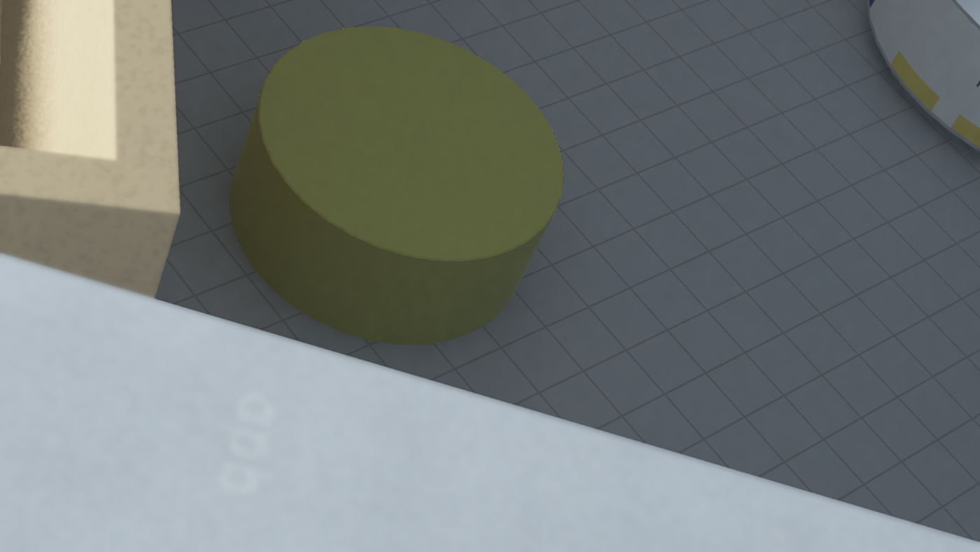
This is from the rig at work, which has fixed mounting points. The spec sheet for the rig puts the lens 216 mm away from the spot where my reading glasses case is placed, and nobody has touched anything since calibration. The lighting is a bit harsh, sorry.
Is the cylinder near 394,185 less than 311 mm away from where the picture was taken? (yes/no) no
